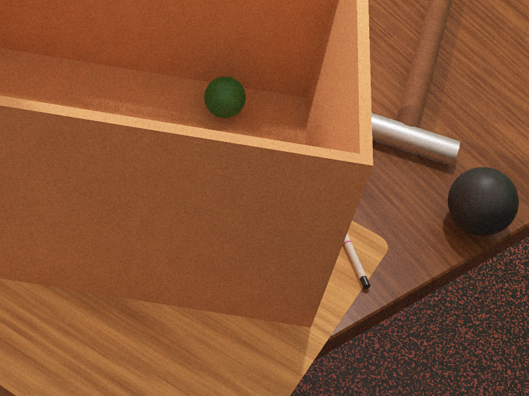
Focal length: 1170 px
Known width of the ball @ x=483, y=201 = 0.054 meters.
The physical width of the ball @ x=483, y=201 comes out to 0.054 meters.
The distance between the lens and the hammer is 1.026 meters.
